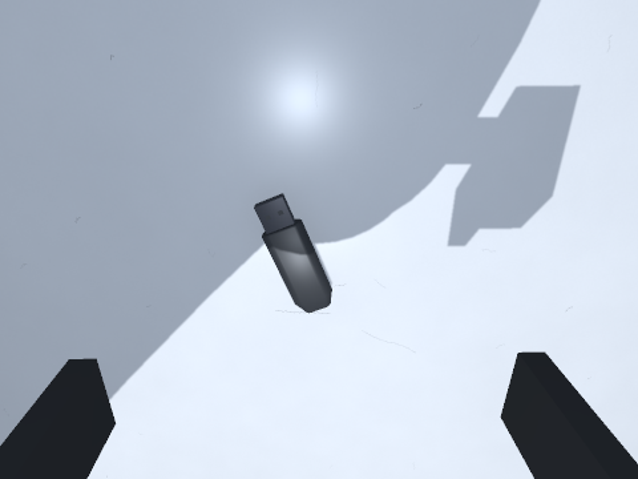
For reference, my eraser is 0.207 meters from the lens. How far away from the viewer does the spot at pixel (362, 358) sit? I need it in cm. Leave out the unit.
18.5

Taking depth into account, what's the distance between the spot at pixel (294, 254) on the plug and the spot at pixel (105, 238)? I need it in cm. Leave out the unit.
7.7

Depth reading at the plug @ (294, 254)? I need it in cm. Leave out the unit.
15.4

